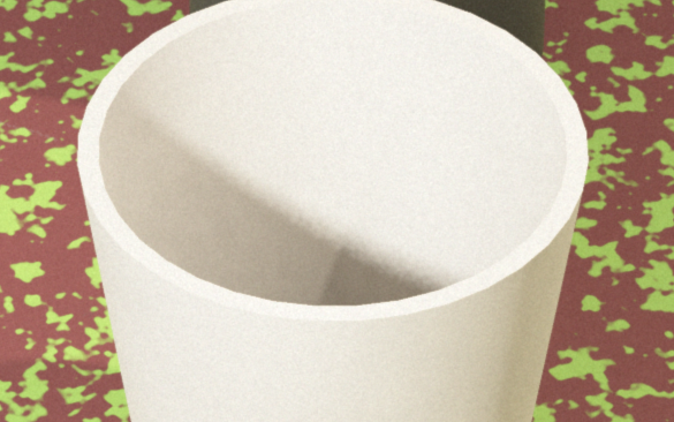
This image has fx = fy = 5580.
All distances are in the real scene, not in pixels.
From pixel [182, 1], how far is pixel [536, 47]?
6.3 centimetres.
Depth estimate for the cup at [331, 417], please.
78.4 centimetres.
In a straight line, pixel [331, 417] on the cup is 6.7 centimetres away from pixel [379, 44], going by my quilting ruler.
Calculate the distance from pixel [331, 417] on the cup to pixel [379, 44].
6.7 centimetres.
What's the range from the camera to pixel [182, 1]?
95.1 centimetres.
